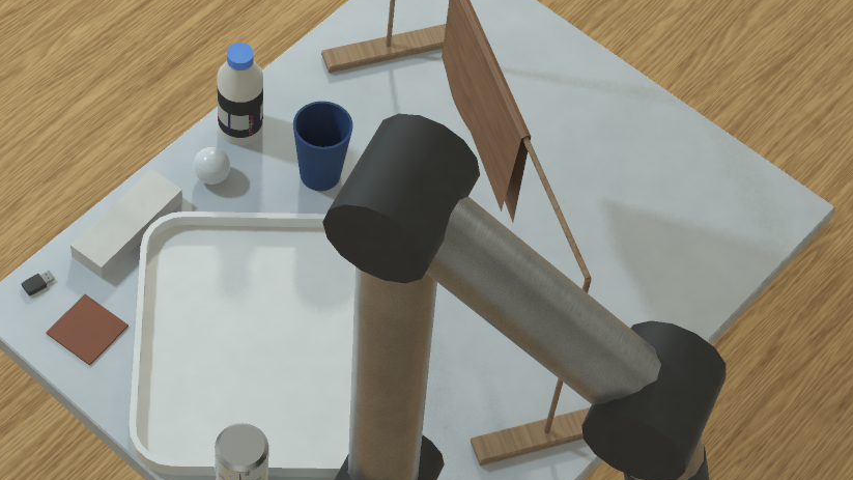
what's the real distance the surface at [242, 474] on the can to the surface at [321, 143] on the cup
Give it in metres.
~0.49 meters
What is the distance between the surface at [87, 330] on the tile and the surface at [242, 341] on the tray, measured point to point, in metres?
~0.17 meters
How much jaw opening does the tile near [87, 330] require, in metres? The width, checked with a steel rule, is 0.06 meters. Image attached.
0.06 meters
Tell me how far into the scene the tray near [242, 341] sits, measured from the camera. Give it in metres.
~2.05 meters
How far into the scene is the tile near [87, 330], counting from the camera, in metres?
~2.05 meters
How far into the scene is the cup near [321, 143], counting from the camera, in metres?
~2.17 meters
